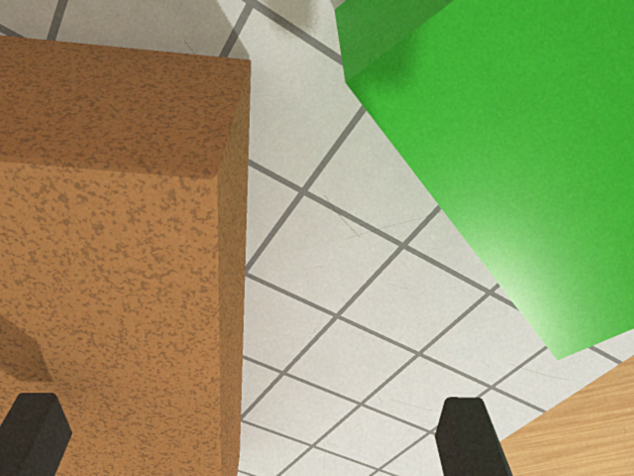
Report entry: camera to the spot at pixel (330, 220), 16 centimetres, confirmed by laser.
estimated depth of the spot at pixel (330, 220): 16 centimetres
